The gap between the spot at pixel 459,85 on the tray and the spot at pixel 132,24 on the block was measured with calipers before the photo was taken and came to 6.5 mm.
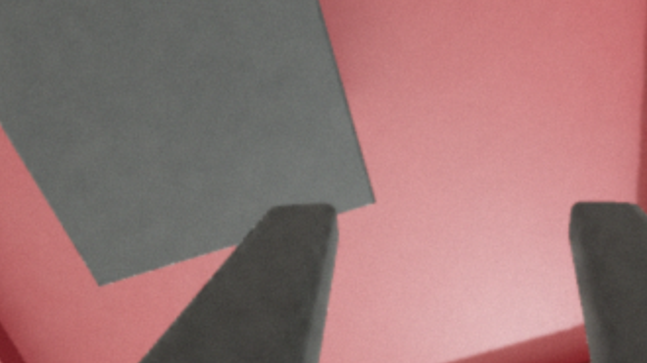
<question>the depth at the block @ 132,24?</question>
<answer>Approx. 9.5 cm</answer>
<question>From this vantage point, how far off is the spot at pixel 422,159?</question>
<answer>Approx. 14.7 cm</answer>
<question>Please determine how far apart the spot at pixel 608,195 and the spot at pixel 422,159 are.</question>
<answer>Approx. 4.4 cm</answer>
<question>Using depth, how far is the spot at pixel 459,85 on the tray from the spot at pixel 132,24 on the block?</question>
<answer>That 6.5 mm doesn't fit this picture. I'd estimate 6.5 cm.</answer>
